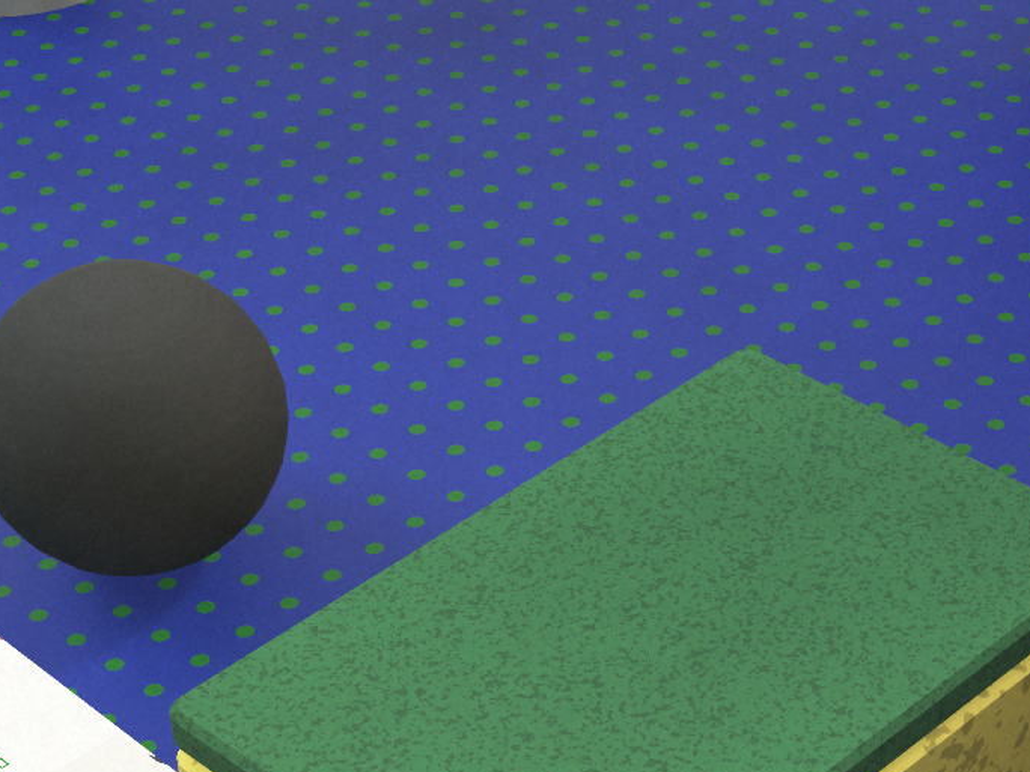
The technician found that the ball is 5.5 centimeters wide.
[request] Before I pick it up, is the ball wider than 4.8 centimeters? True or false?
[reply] True.
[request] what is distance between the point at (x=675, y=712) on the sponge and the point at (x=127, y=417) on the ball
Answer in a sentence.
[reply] In the real scene, the point at (x=675, y=712) on the sponge and the point at (x=127, y=417) on the ball are separated by 11.8 centimeters, point to point.
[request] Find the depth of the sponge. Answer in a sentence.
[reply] The depth at the sponge is 44 centimeters.
